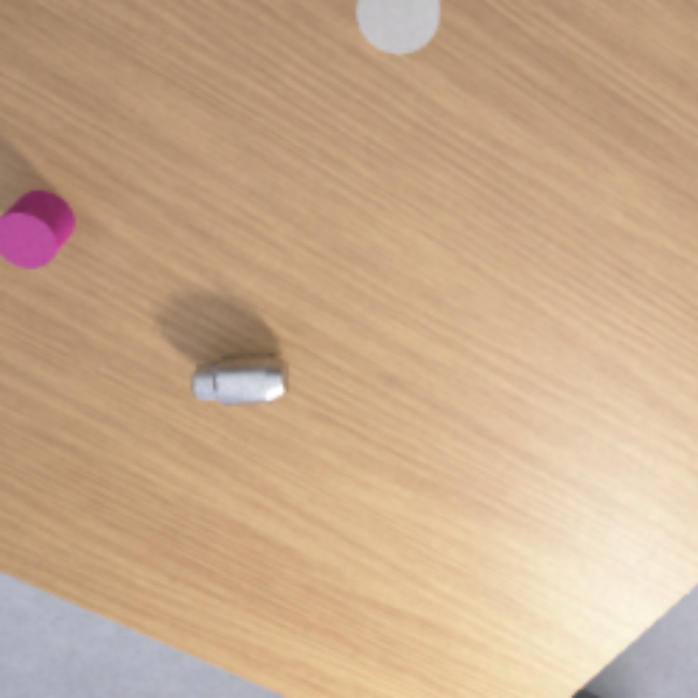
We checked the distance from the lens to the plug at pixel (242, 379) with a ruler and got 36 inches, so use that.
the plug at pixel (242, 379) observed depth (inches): 36
